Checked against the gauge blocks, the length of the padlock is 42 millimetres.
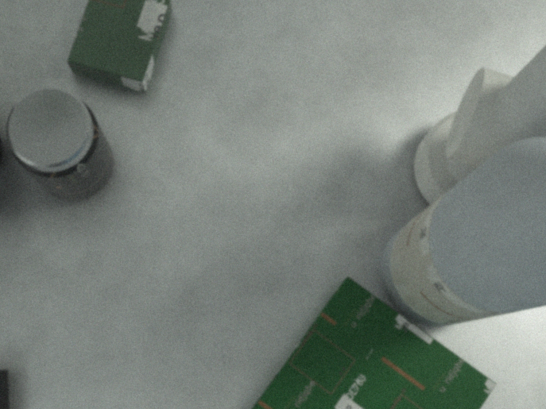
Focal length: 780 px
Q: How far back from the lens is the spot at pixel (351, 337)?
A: 602 millimetres.
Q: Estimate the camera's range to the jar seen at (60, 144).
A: 540 millimetres.
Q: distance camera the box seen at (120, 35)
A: 642 millimetres.
